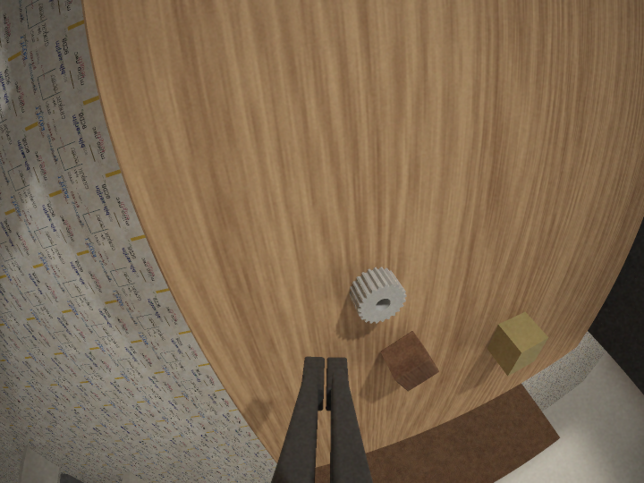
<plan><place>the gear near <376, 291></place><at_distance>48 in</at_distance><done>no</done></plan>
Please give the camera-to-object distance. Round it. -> About 7 in
